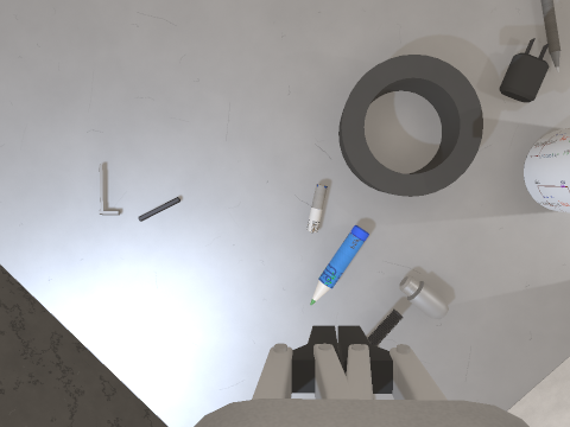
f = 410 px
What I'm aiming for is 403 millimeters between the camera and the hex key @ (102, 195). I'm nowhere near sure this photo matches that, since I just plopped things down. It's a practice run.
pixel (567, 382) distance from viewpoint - 719 millimeters
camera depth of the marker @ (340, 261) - 368 millimeters
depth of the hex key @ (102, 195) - 392 millimeters
